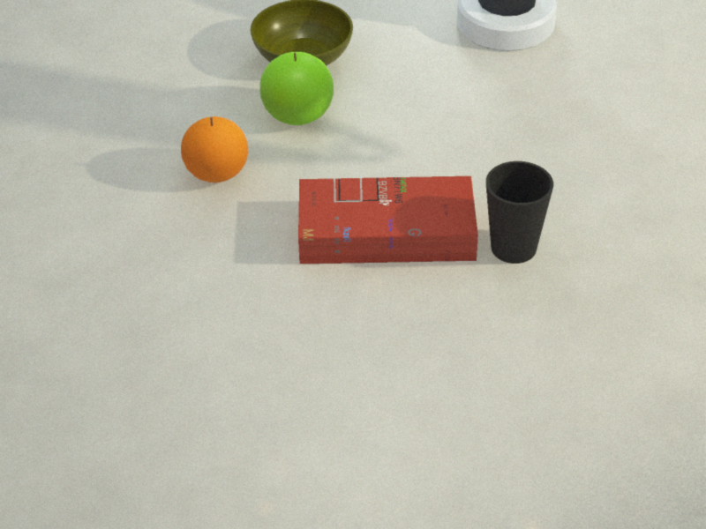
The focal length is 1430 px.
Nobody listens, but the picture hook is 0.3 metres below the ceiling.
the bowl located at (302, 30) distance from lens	1.72 metres.
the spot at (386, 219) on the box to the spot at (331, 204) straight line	0.06 metres.
